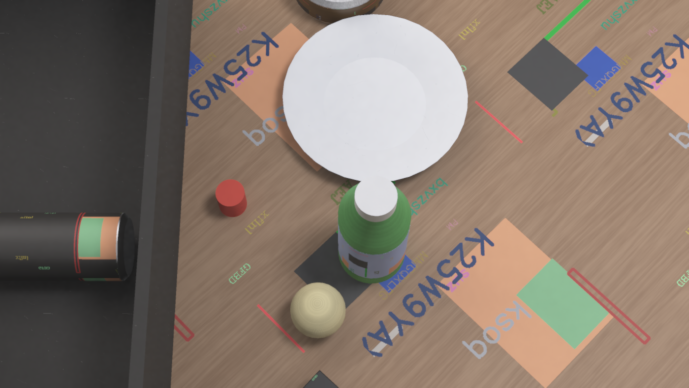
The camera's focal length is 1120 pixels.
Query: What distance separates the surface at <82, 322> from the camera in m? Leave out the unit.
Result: 0.876
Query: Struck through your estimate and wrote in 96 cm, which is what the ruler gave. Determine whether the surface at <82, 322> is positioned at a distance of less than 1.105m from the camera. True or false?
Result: True.
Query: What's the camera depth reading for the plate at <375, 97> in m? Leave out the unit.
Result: 1.034
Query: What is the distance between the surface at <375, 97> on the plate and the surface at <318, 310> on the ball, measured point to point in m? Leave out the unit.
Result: 0.223
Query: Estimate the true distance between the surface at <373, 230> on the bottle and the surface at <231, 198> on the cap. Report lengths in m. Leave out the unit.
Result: 0.16
